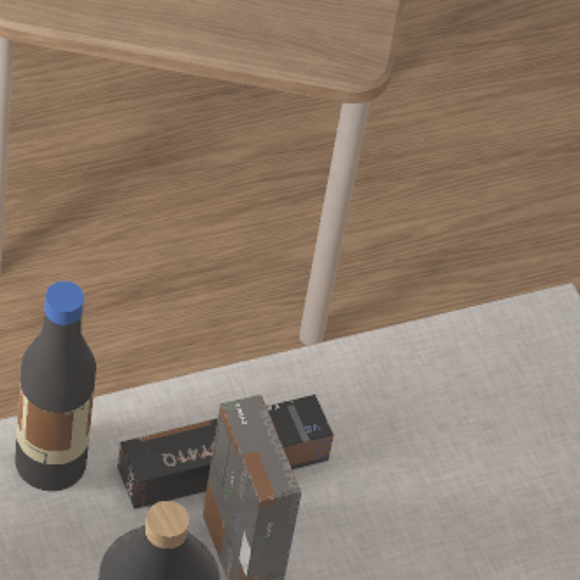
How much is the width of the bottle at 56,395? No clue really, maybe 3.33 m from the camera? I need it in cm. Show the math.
Depth ≈ 250.0 cm
Edges: (20, 382), (93, 388)
Size in pixels = √((93 − 20)² + (388 − 382)²) = 73 px
Focal length ≈ 3140 px
True size = depth × size in pixels / focal length = 250.0 × 73 / 3140 = 5.8 cm
